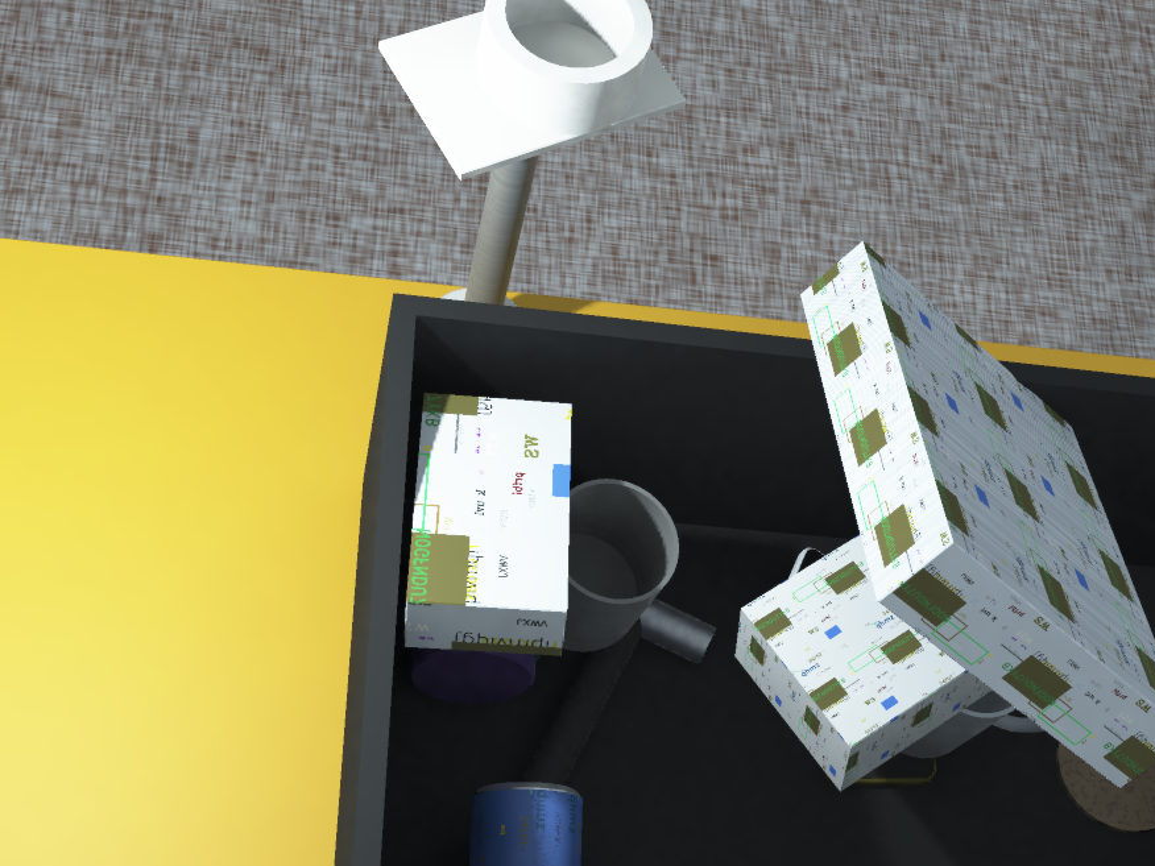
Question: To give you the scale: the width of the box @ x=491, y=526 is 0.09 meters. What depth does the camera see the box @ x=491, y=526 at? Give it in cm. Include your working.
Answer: Actual size ≈ 9.0 cm (your figure)
Endpoints: (413, 519), (568, 529)
Size in the image = sqrt((568 - 413)^2 + (529 - 519)^2) = 155 px
Focal length ≈ 2360 px
Distance from the camera = focal length * actual size / size in the image = 2360 * 9.0 / 155 = 137.0 cm
